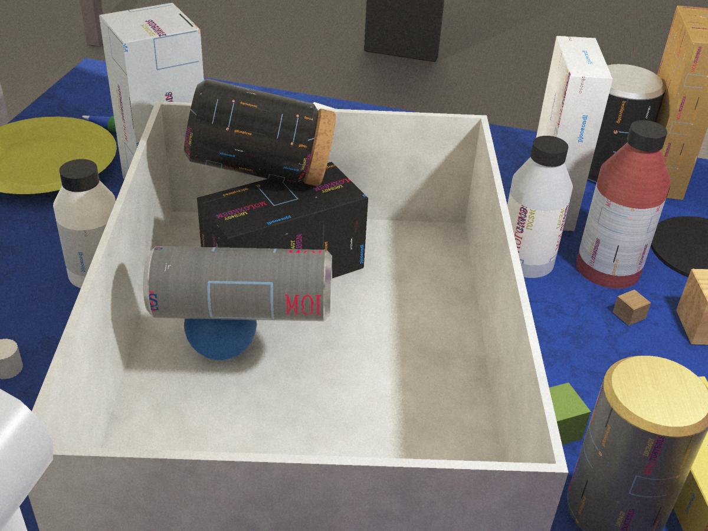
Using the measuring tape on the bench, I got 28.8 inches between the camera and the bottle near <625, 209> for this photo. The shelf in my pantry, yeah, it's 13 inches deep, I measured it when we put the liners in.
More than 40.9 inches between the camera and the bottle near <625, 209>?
No
